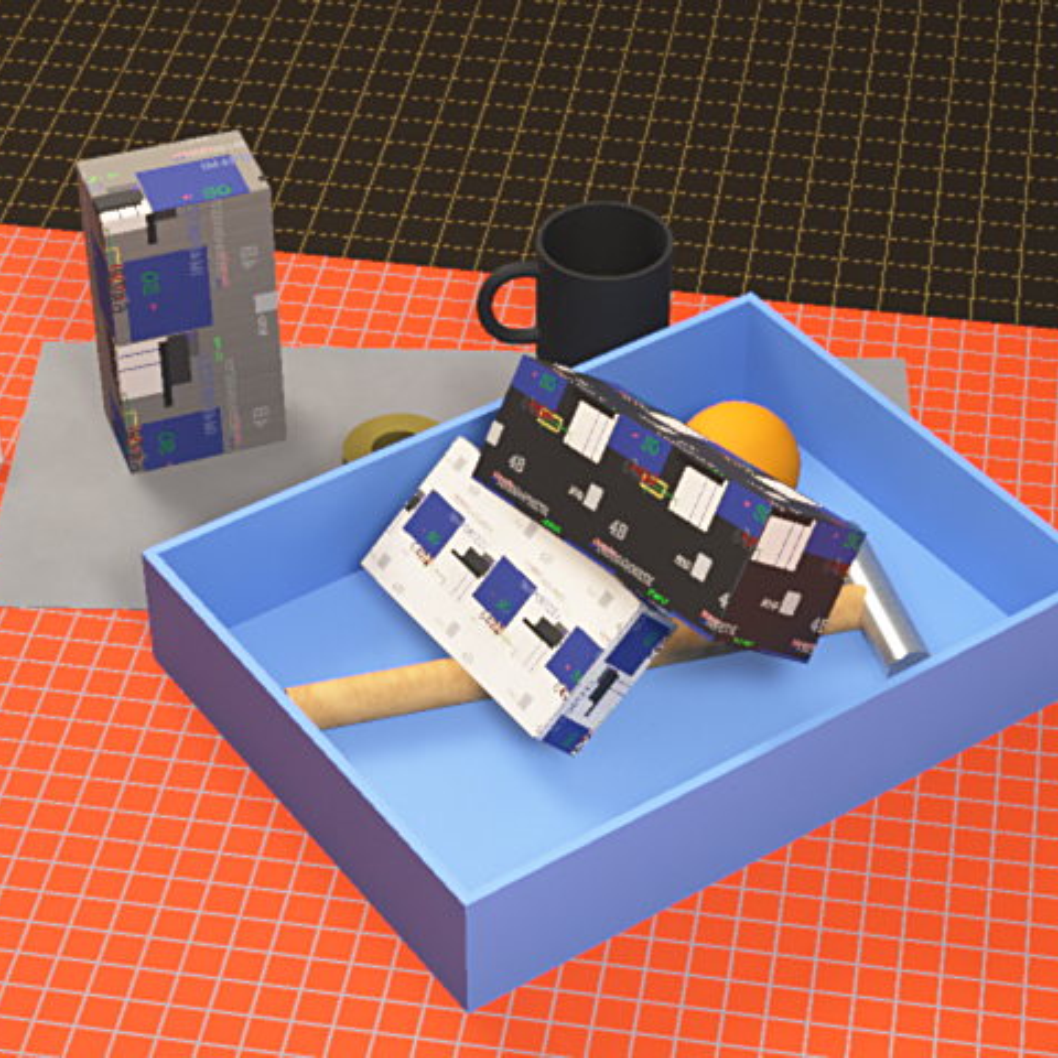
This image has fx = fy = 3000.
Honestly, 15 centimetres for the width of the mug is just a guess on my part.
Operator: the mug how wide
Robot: 12 centimetres
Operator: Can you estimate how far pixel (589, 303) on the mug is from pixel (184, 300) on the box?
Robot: 24 centimetres
